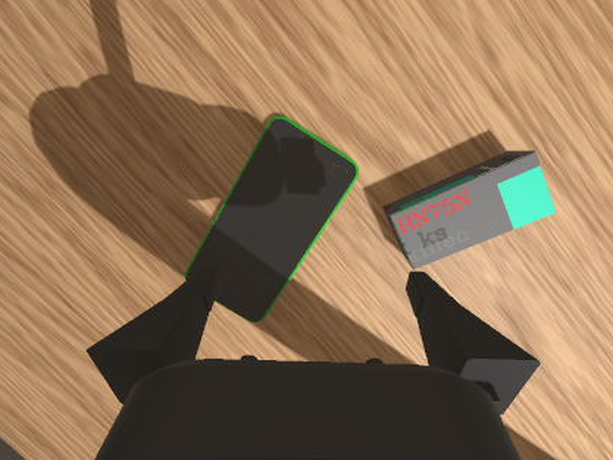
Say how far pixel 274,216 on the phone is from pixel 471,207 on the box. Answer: It comes to 13.8 centimetres.
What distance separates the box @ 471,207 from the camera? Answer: 18.5 centimetres from the camera.
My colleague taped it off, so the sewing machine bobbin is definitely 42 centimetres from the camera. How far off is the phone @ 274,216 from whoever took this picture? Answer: The phone @ 274,216 sits about 22.3 centimetres away.
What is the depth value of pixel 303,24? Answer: 19.2 centimetres from the camera.
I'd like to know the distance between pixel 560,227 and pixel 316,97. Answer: Approximately 20.7 centimetres.
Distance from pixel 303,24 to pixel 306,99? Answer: Around 4.9 centimetres.
